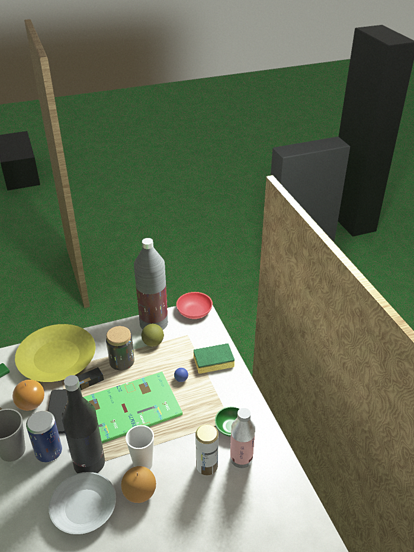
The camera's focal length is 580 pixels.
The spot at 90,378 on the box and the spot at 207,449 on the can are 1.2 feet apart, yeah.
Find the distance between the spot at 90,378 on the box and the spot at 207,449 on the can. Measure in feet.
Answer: In the real scene, the spot at 90,378 on the box and the spot at 207,449 on the can are separated by 1.2 feet, point to point.
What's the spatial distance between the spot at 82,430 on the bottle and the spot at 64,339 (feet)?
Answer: The 3D distance between the spot at 82,430 on the bottle and the spot at 64,339 comes to 1.4 feet.
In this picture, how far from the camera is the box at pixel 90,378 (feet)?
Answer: The scene depth at the box at pixel 90,378 is 4.4 feet.
